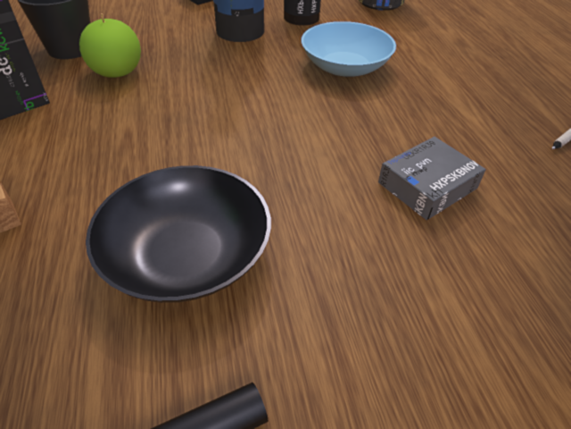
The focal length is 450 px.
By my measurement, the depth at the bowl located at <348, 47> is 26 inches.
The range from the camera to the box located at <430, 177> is 17 inches.
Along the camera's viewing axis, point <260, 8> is 26 inches out.
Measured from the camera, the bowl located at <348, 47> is 26 inches away.
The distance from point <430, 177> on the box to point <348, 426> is 10 inches.
